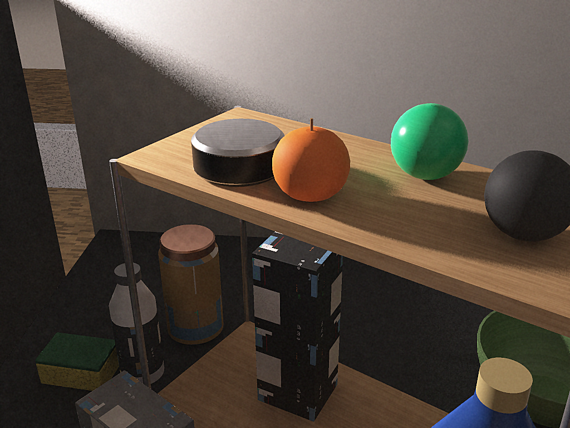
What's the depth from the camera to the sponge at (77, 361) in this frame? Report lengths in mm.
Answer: 786 mm.
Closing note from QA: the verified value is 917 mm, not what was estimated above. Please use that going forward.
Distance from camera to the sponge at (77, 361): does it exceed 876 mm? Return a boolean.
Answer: True
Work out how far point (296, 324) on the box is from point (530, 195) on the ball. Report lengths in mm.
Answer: 365 mm.
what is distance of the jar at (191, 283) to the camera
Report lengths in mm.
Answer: 953 mm.
